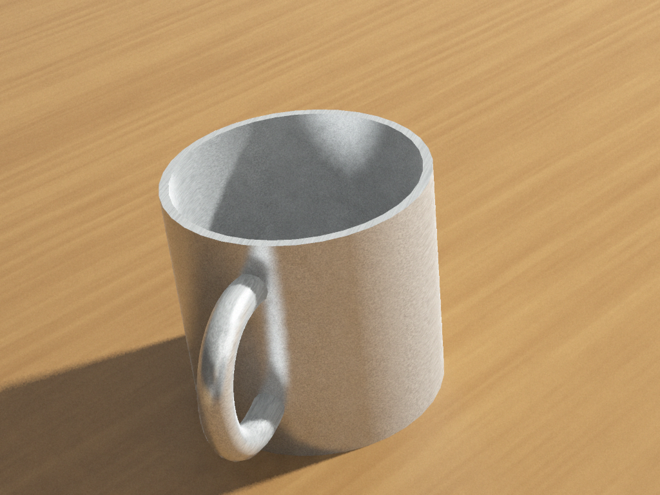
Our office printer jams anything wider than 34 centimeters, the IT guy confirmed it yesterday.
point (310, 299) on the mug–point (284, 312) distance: 0.9 centimeters
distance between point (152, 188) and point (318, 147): 14 centimeters
